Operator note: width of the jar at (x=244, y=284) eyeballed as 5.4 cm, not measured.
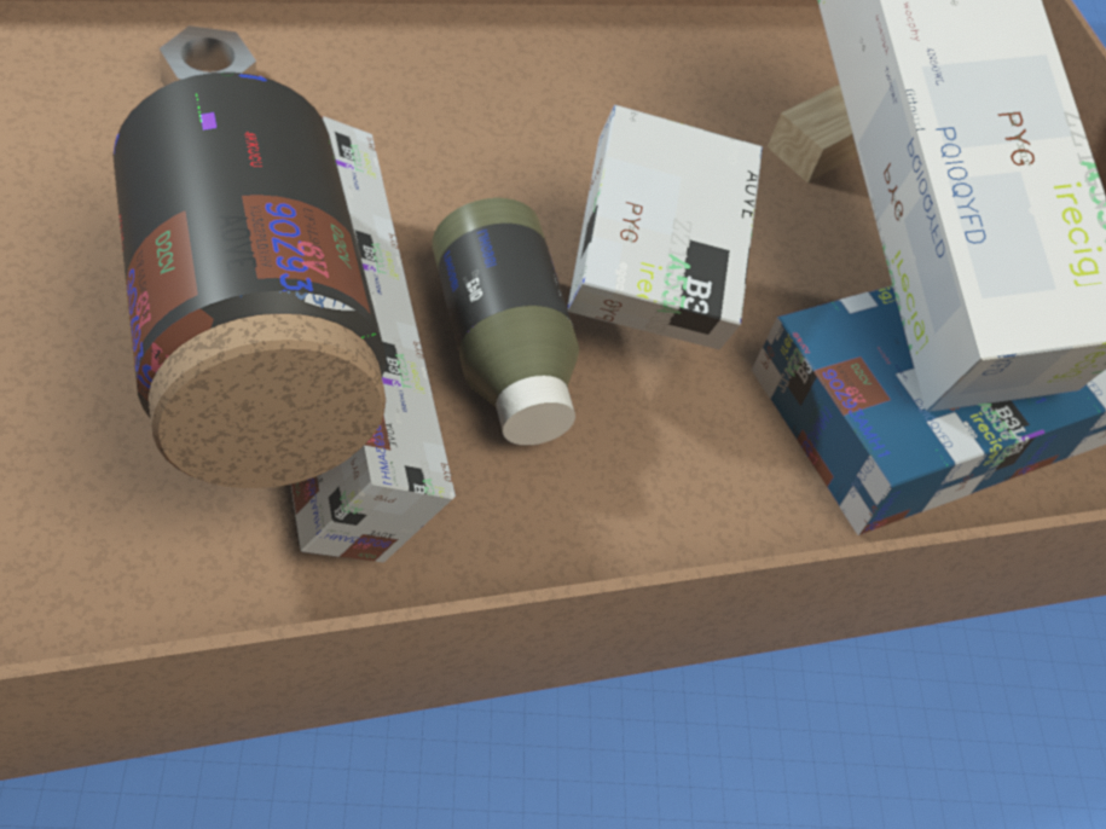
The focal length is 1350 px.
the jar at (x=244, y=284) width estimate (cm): 7.8
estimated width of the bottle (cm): 4.7
